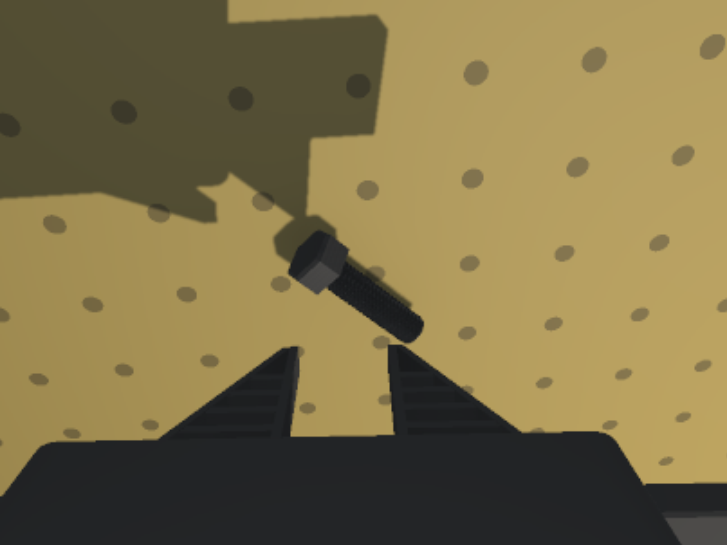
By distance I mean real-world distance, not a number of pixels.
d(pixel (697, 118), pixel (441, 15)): 7.5 cm
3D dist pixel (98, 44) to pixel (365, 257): 8.8 cm
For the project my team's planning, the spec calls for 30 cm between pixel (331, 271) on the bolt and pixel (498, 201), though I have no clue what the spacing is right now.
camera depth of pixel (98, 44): 13.5 cm
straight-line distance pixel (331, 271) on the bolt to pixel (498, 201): 5.2 cm
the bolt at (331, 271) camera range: 15.9 cm
